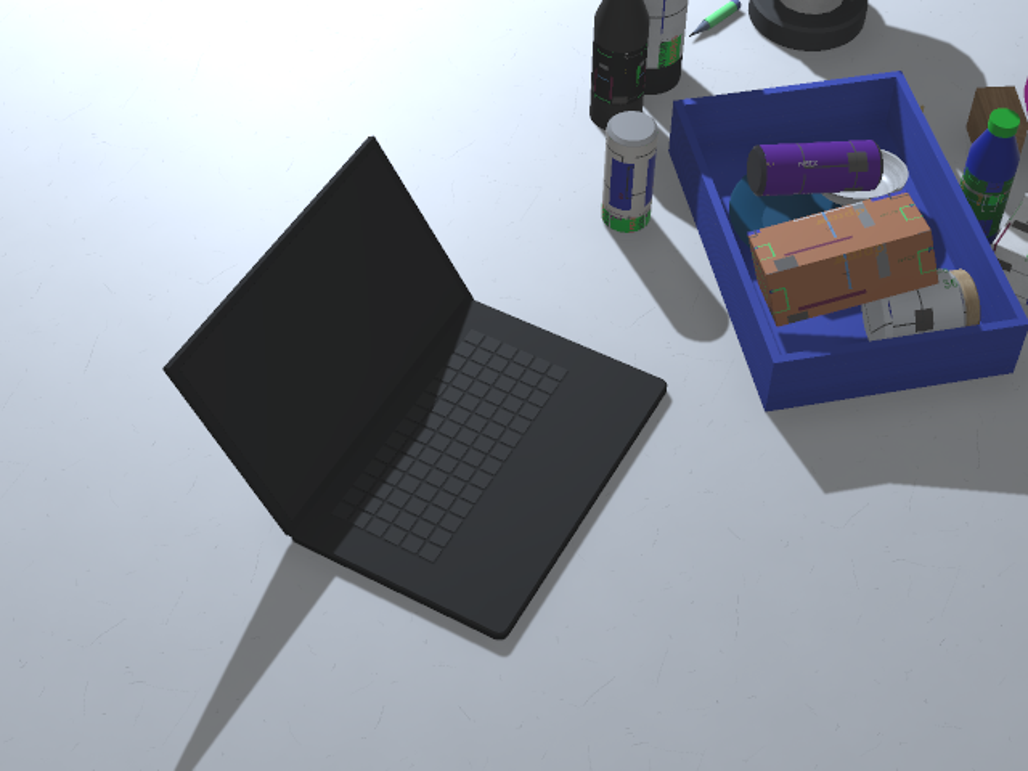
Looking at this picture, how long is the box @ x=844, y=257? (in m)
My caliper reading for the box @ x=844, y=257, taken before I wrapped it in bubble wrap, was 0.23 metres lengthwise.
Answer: 0.23
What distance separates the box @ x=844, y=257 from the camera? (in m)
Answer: 2.34
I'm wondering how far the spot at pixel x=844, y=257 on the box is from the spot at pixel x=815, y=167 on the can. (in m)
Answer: 0.22
